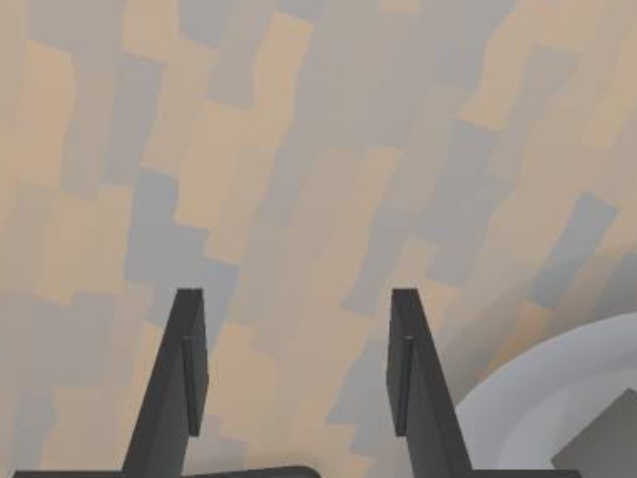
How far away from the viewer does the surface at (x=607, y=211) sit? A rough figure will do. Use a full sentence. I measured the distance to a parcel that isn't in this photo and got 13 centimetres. The z-distance from the camera to the surface at (x=607, y=211) is 25 centimetres.
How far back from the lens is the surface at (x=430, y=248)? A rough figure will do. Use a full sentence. The scene depth at the surface at (x=430, y=248) is 25 centimetres.
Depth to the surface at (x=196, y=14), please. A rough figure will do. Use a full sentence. The scene depth at the surface at (x=196, y=14) is 21 centimetres.
